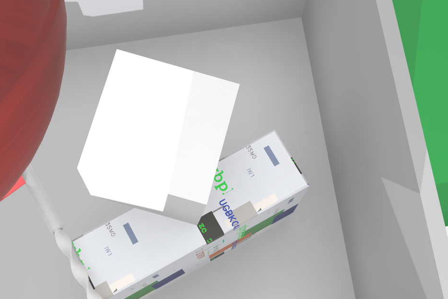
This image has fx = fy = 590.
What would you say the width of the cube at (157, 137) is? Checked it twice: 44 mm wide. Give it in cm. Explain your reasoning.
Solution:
Real size ≈ 4.4 cm (as stated)
Answer: 4.4 cm
